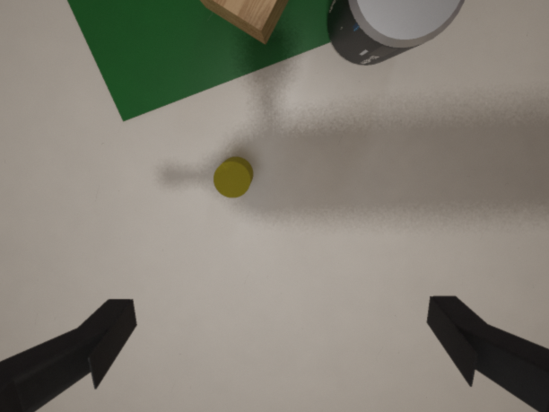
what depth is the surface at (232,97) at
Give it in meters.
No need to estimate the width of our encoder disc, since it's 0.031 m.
Around 0.331 m
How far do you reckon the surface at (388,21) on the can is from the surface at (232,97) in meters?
Around 0.166 m
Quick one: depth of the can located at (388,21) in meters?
Around 0.208 m
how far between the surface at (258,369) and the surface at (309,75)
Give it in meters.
Around 0.346 m
